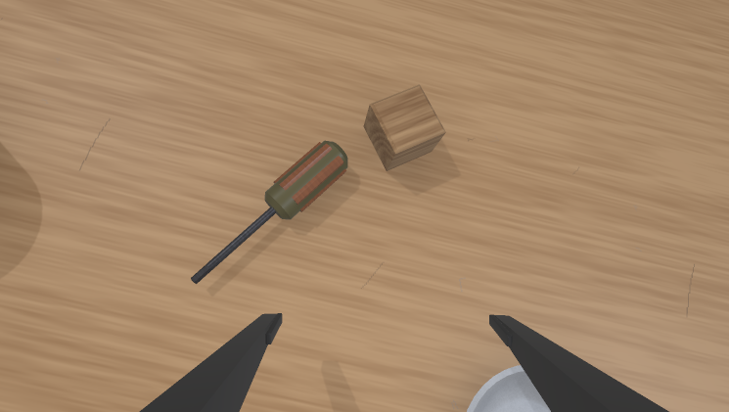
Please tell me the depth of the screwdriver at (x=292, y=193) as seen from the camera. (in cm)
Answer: The depth is 21cm.
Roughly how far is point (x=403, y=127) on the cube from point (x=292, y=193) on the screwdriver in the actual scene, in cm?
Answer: My estimate is 7cm.
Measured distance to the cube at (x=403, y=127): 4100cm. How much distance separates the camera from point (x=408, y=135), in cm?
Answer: Point (x=408, y=135) sits about 21cm away.
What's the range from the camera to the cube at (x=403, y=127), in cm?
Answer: That 4100cm doesn't fit this picture. I'd estimate 22cm.
